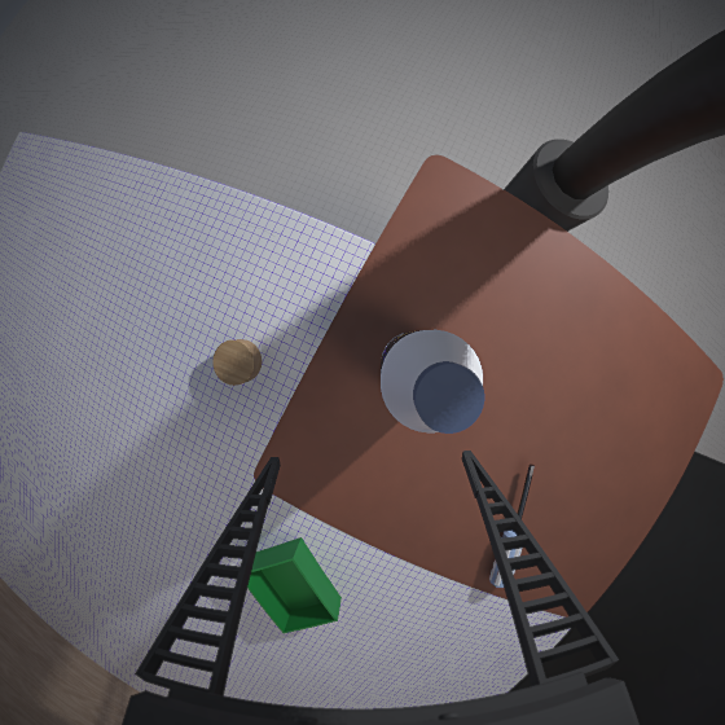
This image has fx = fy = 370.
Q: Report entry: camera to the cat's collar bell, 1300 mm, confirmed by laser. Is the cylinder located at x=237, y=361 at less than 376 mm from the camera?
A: yes
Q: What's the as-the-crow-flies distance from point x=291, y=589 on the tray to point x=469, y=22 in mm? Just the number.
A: 1896
